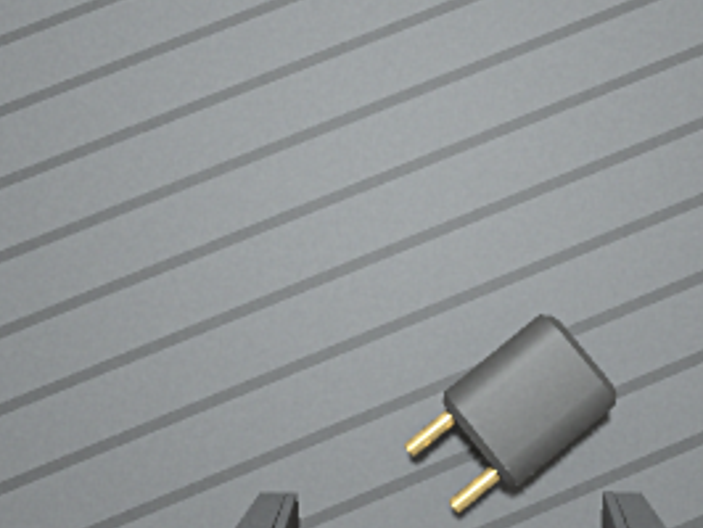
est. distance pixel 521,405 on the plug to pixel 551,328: 2.1 centimetres
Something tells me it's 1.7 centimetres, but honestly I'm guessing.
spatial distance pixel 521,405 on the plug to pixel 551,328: 2.1 centimetres
